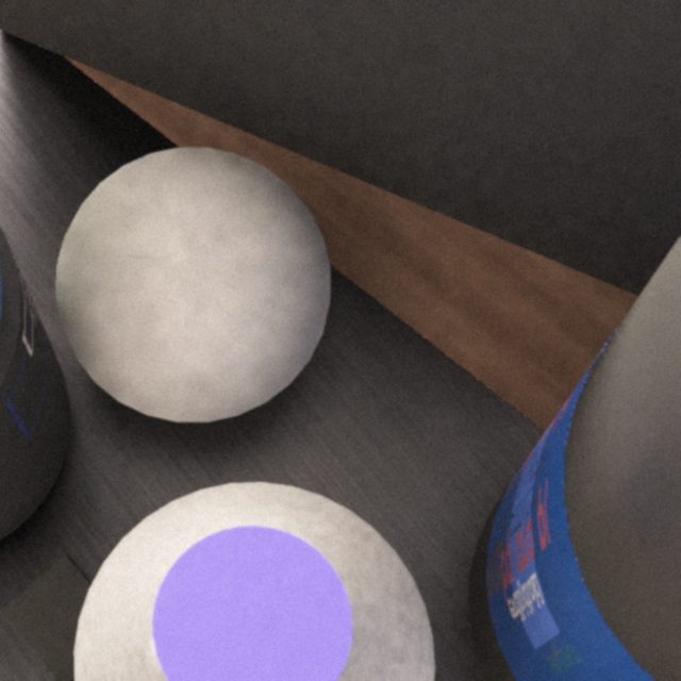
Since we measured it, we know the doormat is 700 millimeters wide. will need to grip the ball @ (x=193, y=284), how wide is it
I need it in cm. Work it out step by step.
Distance from the camera ≈ 45.0 cm
Opposite edges: (56, 285), (330, 285)
Size in pixels = 330 - 56 = 274 px
Focal length ≈ 1910 px
True size = distance from the camera * size in pixels / focal length = 45.0 * 274 / 1910 = 6.5 cm
